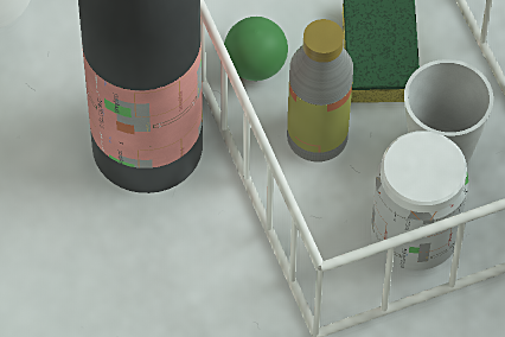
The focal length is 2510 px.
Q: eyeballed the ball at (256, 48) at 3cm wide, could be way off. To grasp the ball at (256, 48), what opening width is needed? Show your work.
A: Depth ≈ 198.0 cm
Edges: (231, 60), (283, 34)
Size in the image = √((283 − 231)² + (60 − 34)²) = 58 px
Physical size = depth × size in the image / focal length = 198.0 × 58 / 2510 = 4.6 cm
